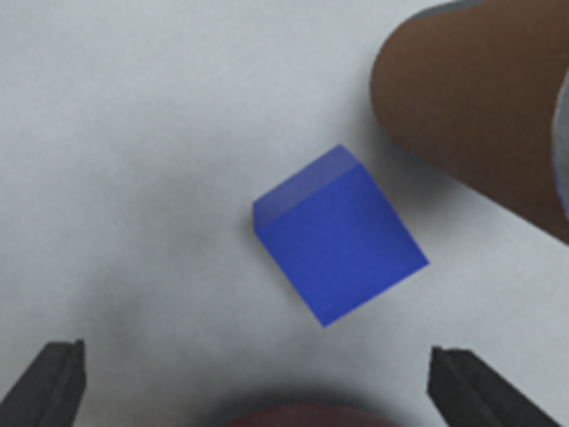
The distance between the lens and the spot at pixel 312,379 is 24.4 centimetres.
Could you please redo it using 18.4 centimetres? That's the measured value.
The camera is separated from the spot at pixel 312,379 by 18.4 centimetres.
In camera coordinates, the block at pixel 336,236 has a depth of 14.1 centimetres.
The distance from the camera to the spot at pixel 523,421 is 7.9 centimetres.
